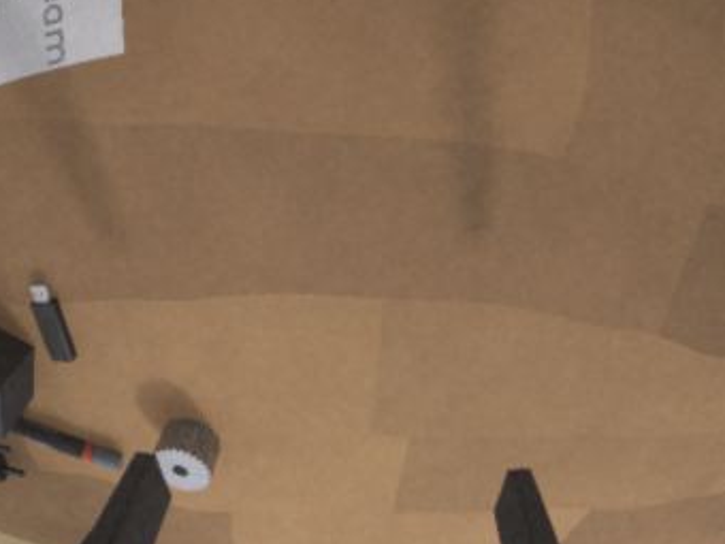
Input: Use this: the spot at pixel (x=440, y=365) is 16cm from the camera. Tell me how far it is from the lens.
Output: 16cm
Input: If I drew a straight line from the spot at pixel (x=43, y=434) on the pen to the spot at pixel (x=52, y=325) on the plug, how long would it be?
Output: 7cm
